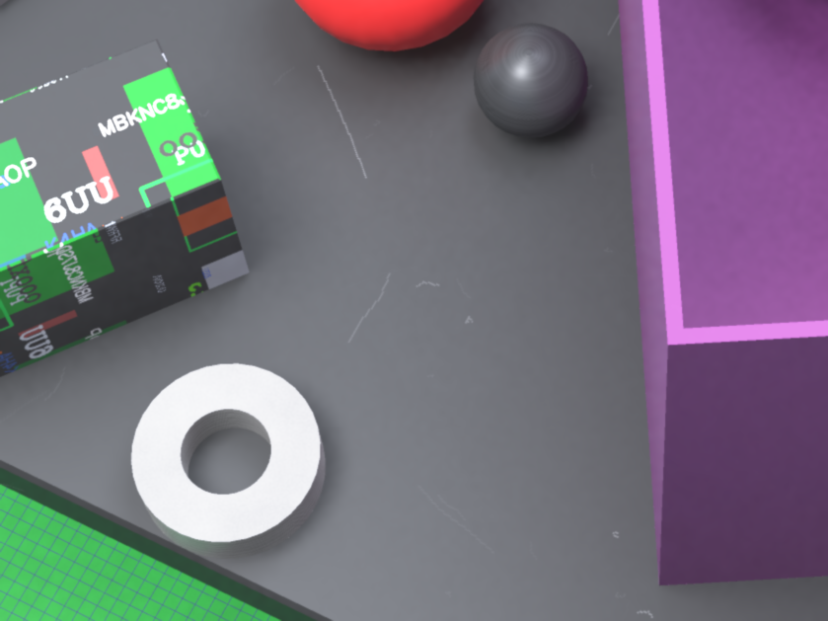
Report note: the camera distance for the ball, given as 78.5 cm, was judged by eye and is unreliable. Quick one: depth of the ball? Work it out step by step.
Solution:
True size ≈ 4.2 cm
Edge pixels: (474, 80), (587, 80)
Apparent size = 587 - 474 = 113 px
Focal length ≈ 2730 px
Distance from the camera = focal length × true size / apparent size = 2730 × 4.2 / 113 = 101.5 cm
